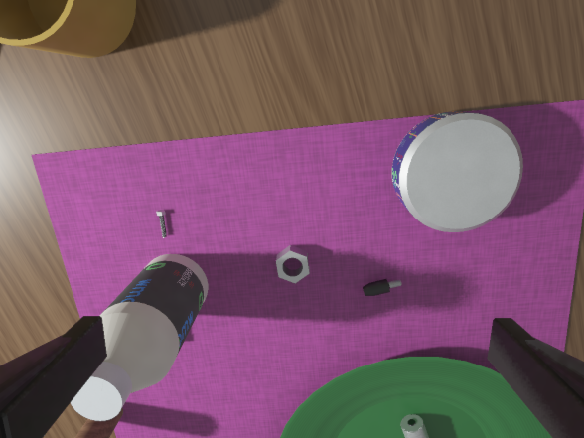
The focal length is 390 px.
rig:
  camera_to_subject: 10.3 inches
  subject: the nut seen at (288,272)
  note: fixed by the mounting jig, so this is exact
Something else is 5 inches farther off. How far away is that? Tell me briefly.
That would be 15.3 inches.
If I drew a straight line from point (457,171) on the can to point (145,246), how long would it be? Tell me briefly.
I get 8 inches.
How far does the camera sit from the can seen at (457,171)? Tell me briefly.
Depth: 8.5 inches.
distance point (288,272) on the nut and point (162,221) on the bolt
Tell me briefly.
I get 3.5 inches.
